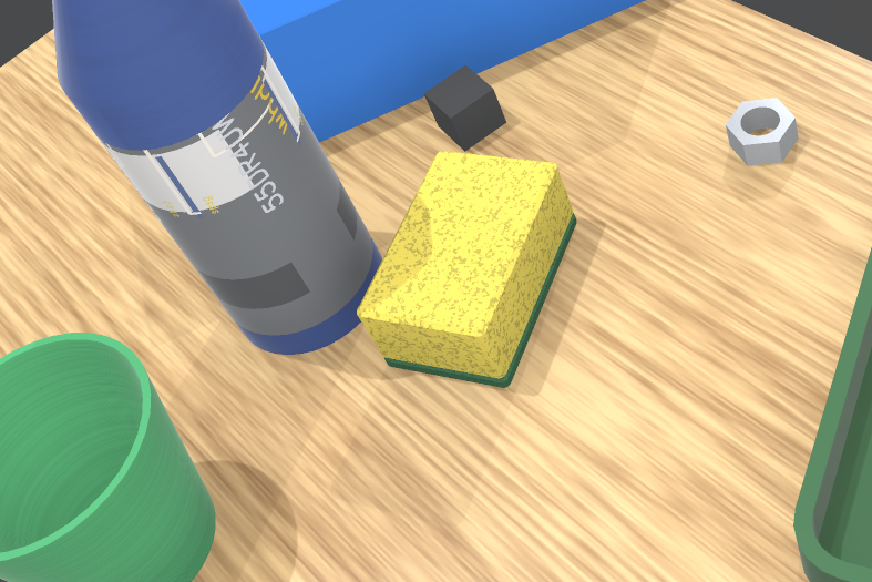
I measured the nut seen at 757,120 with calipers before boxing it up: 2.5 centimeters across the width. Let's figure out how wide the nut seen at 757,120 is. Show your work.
Real span ≈ 2.5 cm (your figure)
No estimate is needed, so the answer is 2.5 cm.
